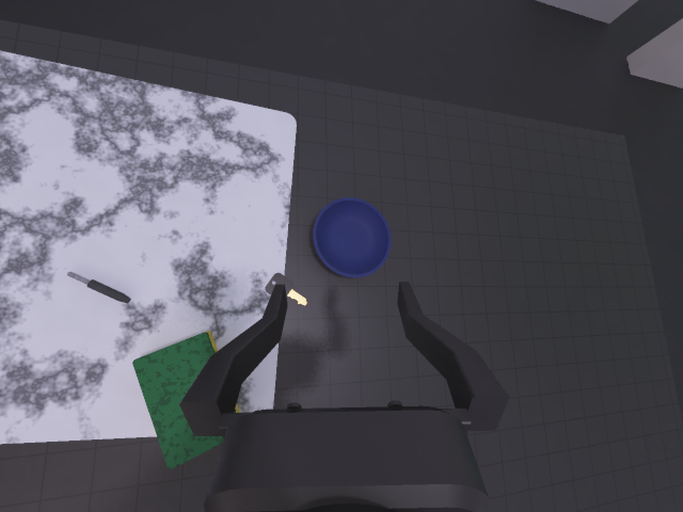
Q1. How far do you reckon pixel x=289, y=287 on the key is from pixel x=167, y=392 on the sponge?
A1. 130 mm

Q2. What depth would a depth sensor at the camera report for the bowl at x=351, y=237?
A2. 336 mm

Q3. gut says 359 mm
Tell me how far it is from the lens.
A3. 336 mm

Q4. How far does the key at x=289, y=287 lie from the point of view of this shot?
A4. 308 mm

